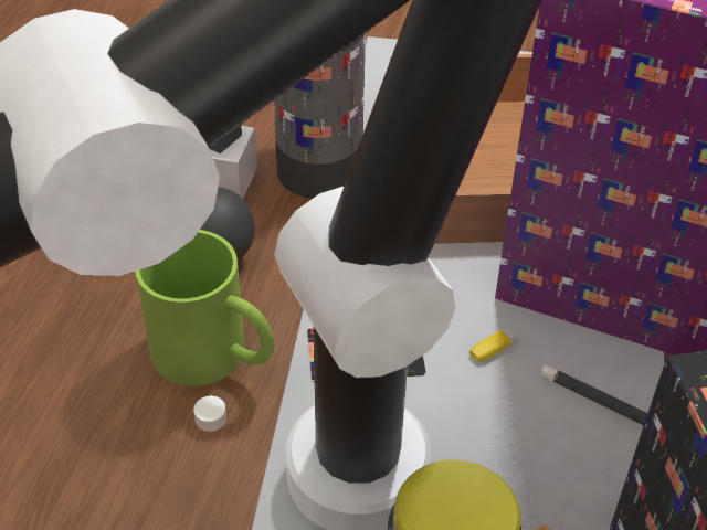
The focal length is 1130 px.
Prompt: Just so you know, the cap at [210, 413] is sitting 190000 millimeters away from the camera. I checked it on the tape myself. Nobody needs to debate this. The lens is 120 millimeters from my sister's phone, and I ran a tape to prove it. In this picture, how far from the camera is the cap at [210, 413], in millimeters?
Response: Roughly 802 millimeters. The 190000 millimeters figure must have the wrong number or unit.

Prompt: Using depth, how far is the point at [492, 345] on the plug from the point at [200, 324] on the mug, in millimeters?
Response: roughly 223 millimeters

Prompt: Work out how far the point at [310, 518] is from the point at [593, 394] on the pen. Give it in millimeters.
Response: roughly 229 millimeters

